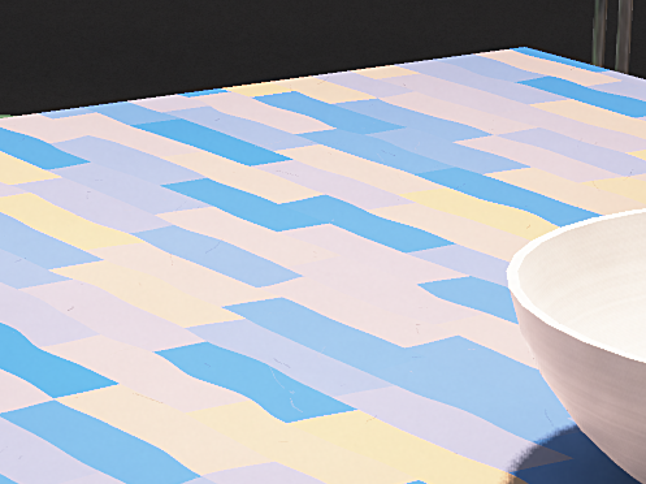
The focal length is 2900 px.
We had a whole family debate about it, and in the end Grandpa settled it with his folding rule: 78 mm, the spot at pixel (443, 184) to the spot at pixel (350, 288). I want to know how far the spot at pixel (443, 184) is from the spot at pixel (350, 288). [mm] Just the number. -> 78
